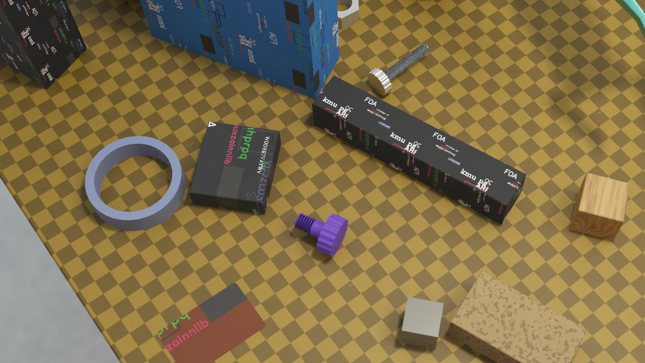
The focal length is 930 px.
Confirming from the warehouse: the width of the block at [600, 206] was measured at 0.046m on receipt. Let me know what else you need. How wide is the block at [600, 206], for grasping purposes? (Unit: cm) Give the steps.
Physical size = 4.6 cm (given)
Answer: 4.6 cm
